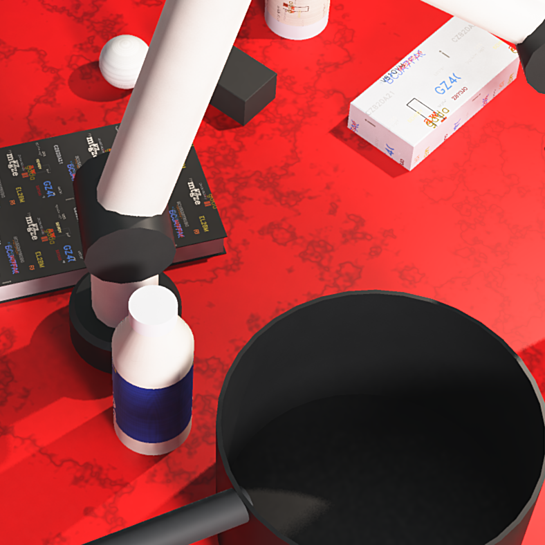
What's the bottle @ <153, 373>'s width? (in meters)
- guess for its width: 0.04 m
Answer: 0.05
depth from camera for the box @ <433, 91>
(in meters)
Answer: 1.51
